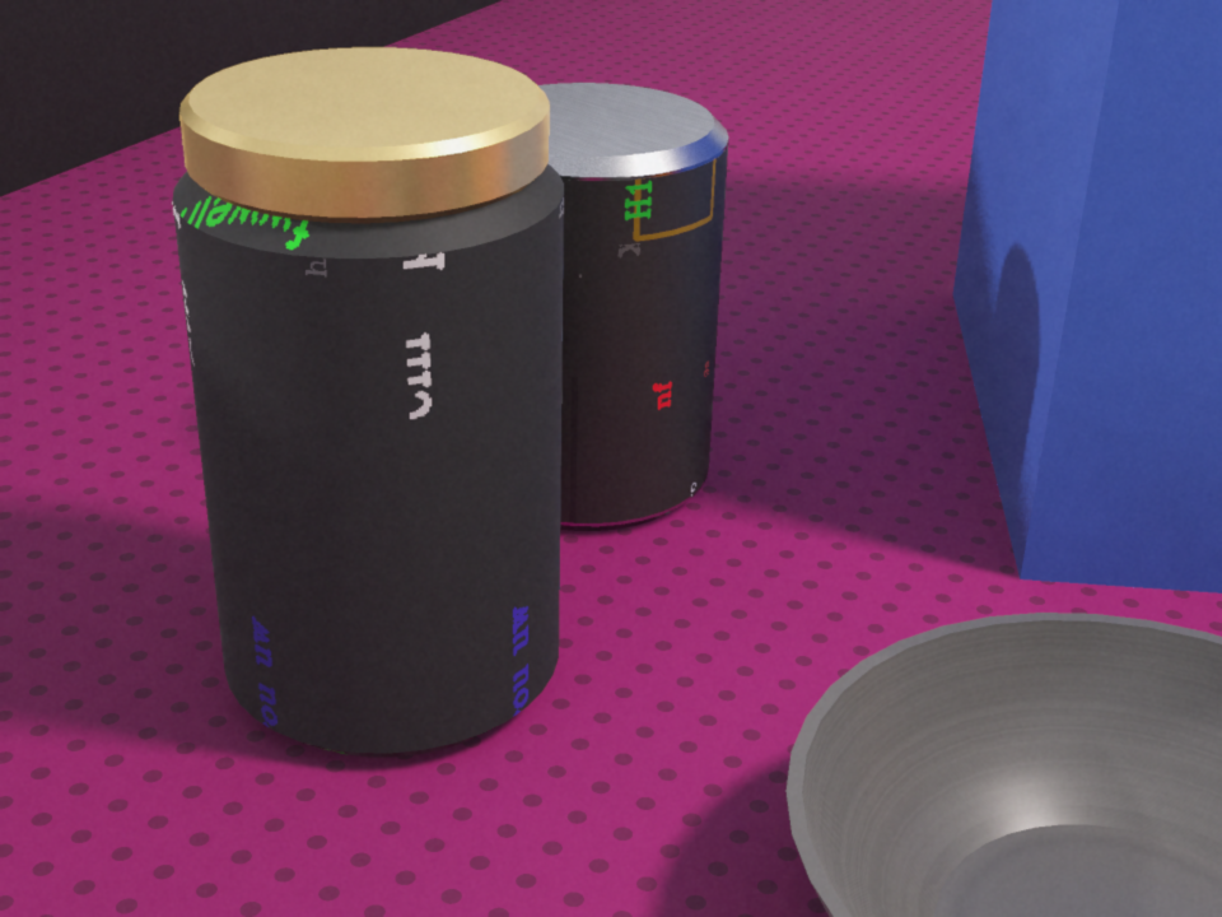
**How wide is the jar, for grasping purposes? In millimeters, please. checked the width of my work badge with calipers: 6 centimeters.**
Around 78 mm.

